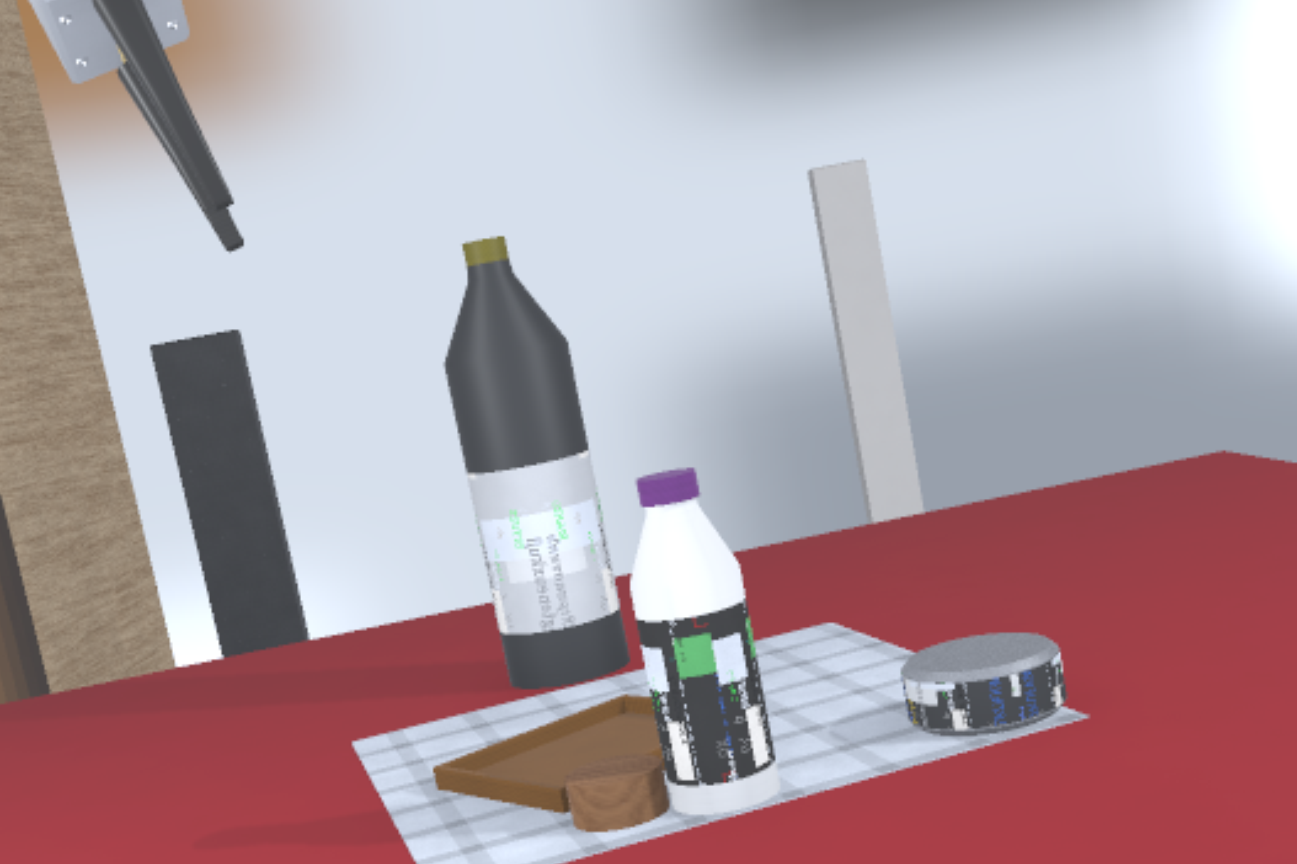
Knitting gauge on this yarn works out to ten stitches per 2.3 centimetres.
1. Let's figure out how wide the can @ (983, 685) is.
In reality, the can @ (983, 685) is 8.2 centimetres wide.
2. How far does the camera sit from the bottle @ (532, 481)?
Measured from the camera, the bottle @ (532, 481) is 119.2 centimetres away.
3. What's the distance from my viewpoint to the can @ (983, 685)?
The range from the camera to the can @ (983, 685) is 89.9 centimetres.
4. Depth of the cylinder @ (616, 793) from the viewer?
The camera is separated from the cylinder @ (616, 793) by 86.3 centimetres.
